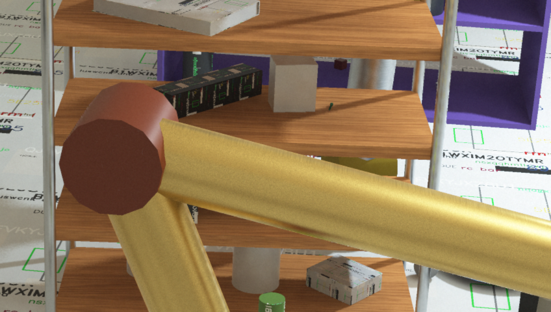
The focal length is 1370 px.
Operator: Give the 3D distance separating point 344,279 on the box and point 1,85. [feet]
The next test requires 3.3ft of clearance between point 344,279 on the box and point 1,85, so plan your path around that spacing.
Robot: approx. 3.7ft
